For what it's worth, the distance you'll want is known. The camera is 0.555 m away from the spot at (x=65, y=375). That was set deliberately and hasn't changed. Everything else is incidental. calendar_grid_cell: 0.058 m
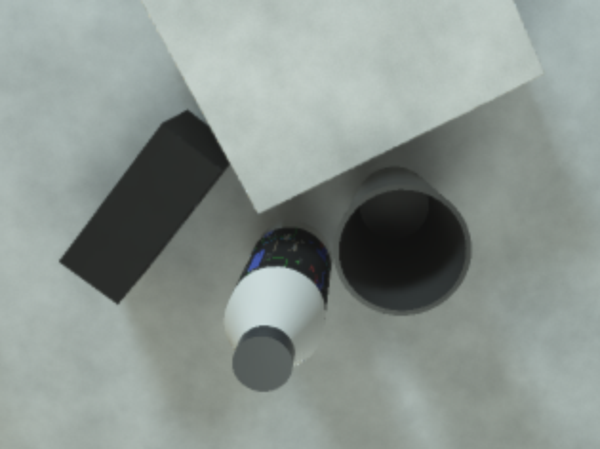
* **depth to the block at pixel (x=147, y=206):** 0.443 m
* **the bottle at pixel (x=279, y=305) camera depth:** 0.385 m
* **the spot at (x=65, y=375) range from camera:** 0.555 m
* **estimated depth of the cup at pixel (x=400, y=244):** 0.491 m
